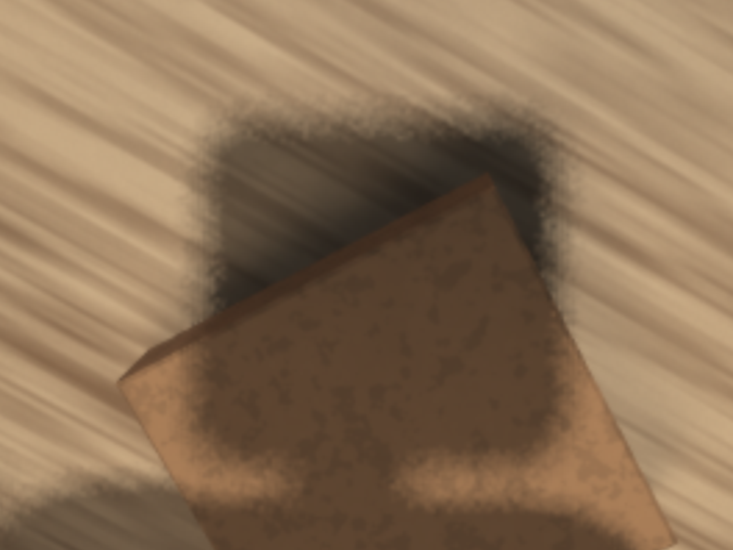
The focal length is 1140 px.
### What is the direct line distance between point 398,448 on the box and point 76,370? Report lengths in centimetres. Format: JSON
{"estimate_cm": 6.3}

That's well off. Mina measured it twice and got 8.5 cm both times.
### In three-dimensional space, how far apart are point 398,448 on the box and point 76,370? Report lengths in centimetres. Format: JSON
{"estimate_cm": 8.5}

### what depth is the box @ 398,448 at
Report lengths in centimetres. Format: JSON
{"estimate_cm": 24.8}

